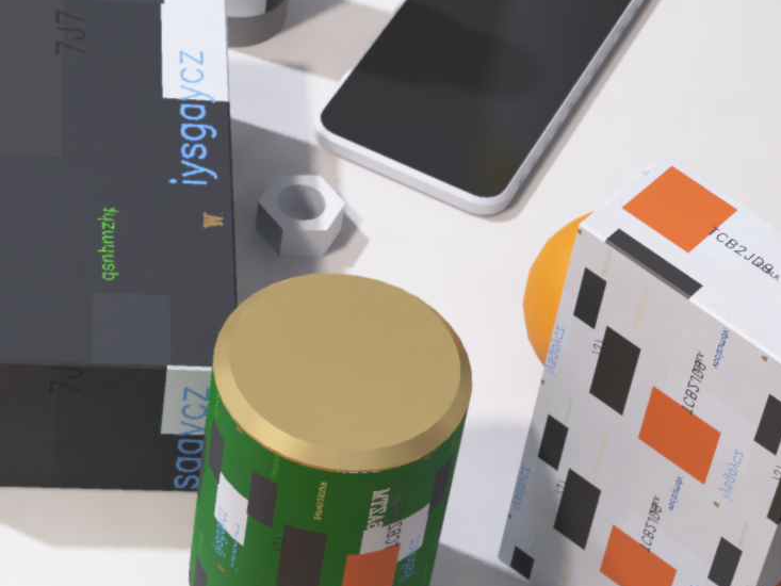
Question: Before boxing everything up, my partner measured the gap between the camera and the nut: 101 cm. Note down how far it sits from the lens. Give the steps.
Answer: Distance ≈ 101.0 cm (given)
There's nothing to calculate: the depth is 101.0 cm.
